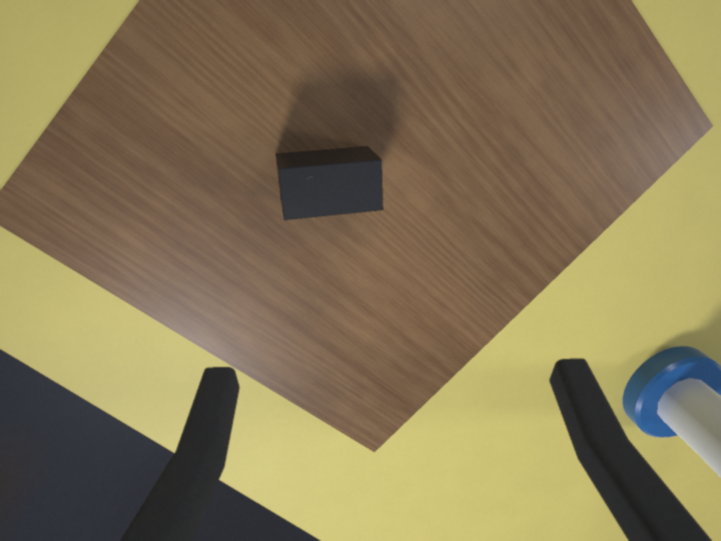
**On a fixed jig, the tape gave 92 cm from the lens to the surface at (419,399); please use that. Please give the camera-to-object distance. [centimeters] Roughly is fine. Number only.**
92

